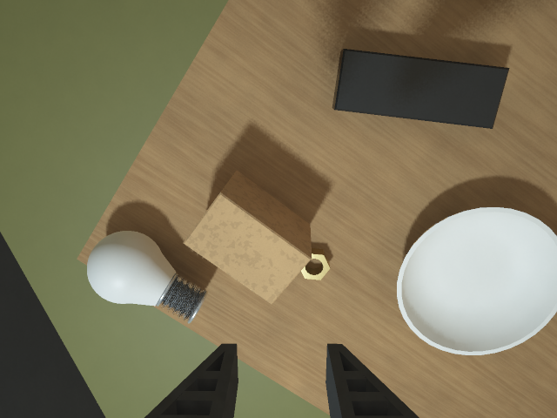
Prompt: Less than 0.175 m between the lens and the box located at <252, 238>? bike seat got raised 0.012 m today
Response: Nope.

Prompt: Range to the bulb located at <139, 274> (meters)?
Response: Approximately 0.251 m.

